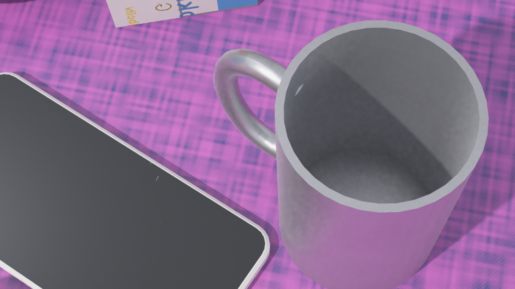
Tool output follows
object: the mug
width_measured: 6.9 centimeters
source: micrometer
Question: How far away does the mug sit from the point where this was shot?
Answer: 33.4 centimeters.

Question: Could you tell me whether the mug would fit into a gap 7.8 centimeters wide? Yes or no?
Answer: Yes.

